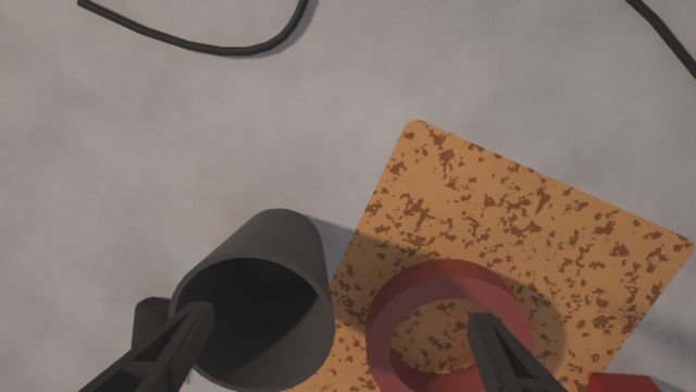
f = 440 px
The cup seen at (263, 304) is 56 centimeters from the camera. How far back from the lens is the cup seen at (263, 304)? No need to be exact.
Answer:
From what you told me, 56 centimeters.
